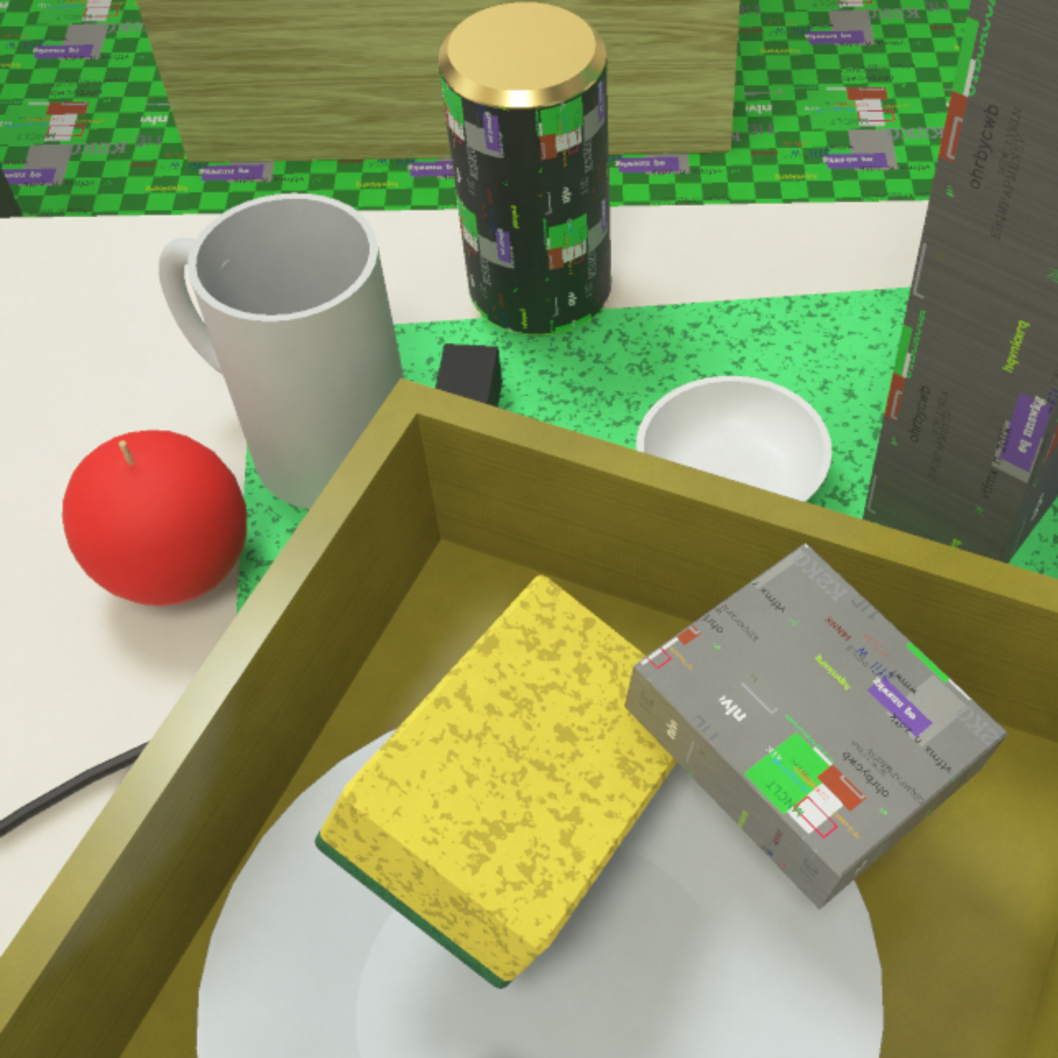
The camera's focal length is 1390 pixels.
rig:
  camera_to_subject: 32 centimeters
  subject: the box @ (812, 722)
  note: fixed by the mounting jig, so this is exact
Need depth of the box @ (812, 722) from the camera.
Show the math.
Distance: about 32.0 cm (your figure)
So the depth is 32.0 cm.
